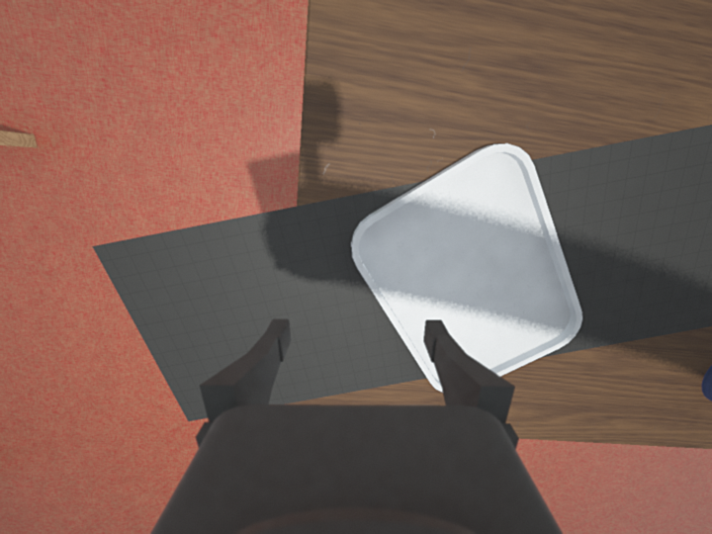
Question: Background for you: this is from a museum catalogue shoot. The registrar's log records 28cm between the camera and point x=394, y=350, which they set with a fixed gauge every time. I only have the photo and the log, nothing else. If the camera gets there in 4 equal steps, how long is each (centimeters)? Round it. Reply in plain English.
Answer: Going by the figure you gave, it's 7cm.

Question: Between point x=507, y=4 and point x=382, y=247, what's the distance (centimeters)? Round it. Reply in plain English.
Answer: I get 19cm.

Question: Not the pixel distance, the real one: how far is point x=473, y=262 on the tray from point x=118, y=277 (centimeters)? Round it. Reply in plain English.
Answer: It comes to 32cm.

